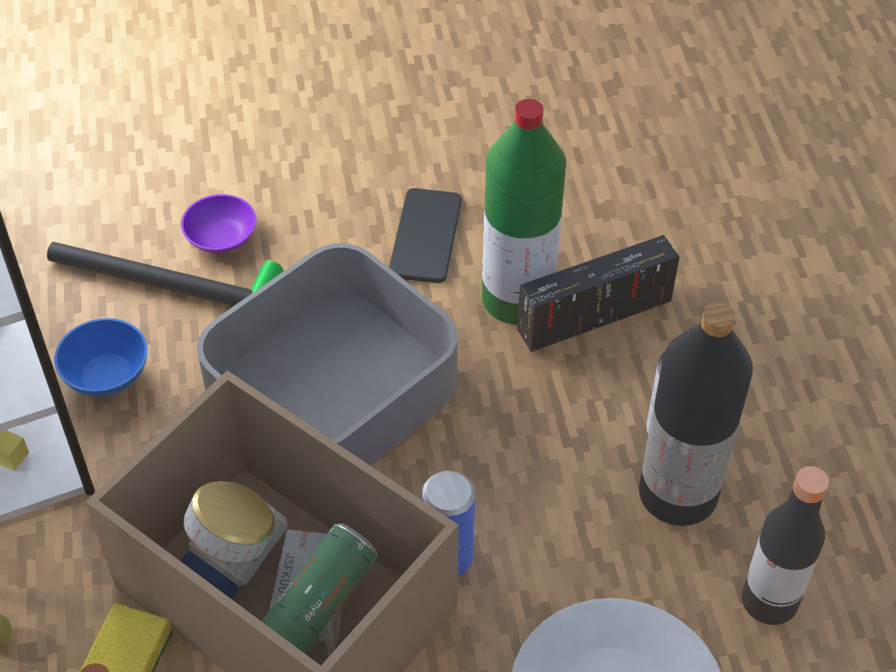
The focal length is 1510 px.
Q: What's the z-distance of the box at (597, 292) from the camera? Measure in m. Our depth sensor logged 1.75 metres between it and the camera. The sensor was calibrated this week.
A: 1.75 metres
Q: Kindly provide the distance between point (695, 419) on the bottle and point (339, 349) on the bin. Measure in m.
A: 0.48 metres
